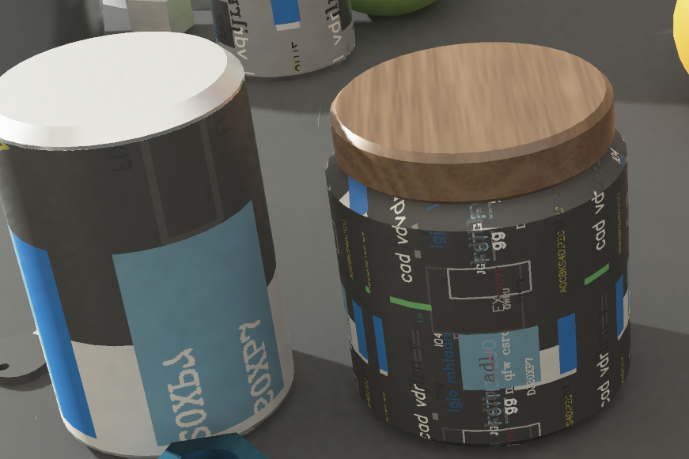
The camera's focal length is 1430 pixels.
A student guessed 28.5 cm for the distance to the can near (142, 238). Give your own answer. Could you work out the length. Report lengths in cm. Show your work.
Depth ≈ 42.1 cm
Edges: (95, 37), (205, 436)
Span in pixels = √((205 − 95)² + (436 − 37)²) = 414 px
True span = depth × span in pixels / focal length = 42.1 × 414 / 1430 = 12.2 cm
